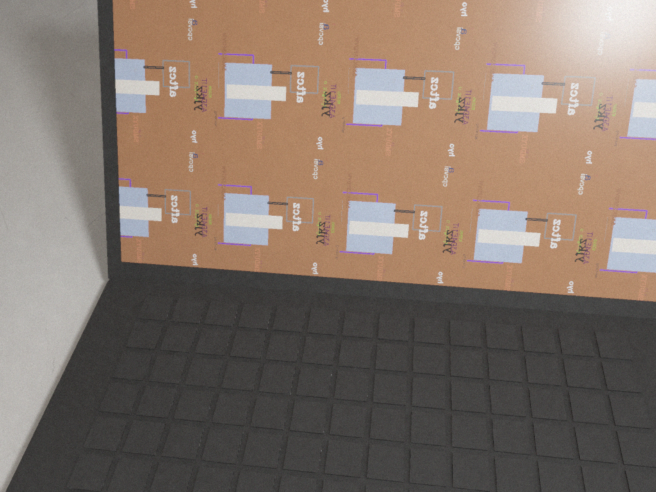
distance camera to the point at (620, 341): 12.6 inches.
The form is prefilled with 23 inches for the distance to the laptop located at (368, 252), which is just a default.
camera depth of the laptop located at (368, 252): 13.4 inches.
